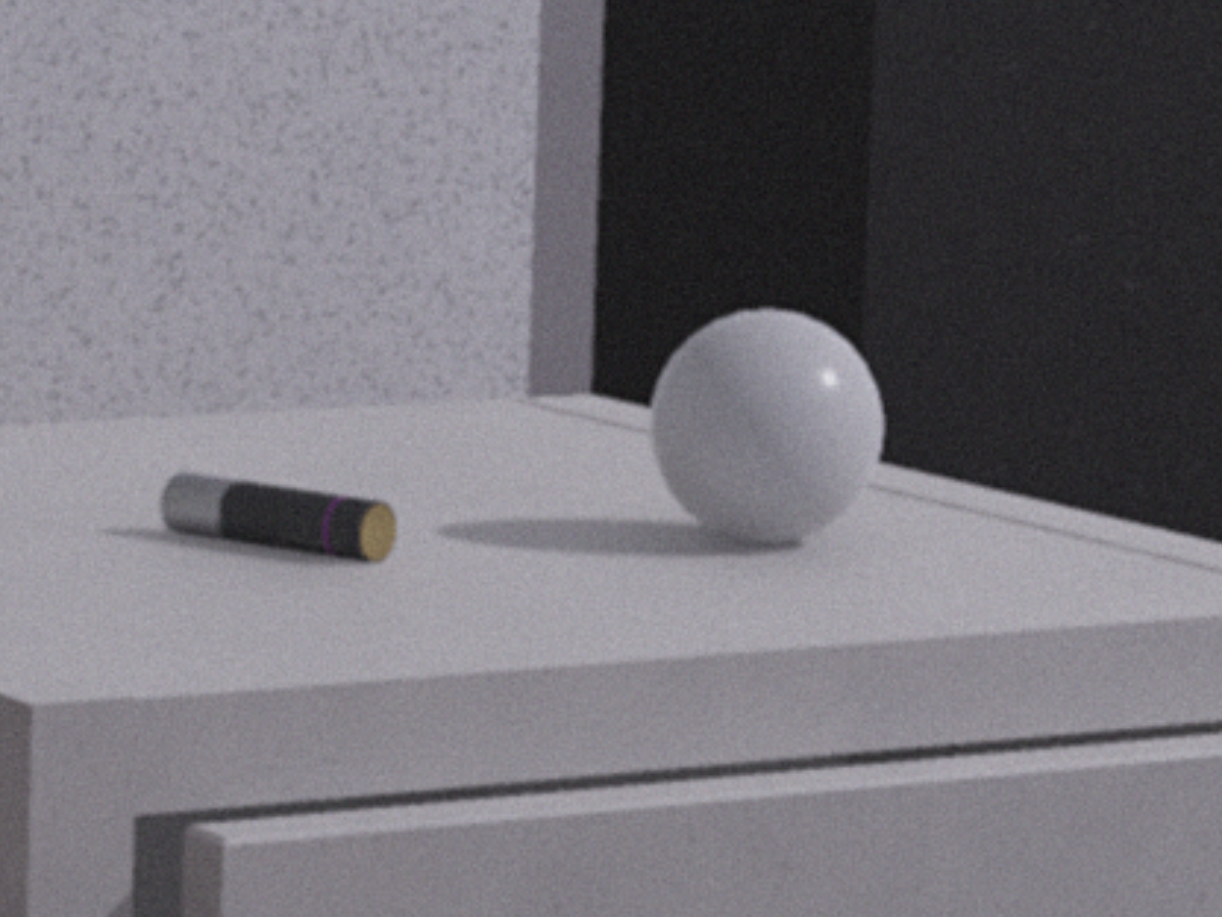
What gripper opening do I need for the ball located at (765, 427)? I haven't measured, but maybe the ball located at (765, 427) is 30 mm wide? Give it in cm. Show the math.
Depth ≈ 113.5 cm
Opposite edges: (650, 427), (879, 427)
Span in pixels = 879 - 650 = 229 px
Focal length ≈ 6690 px
True span = depth × span in pixels / focal length = 113.5 × 229 / 6690 = 3.9 cm
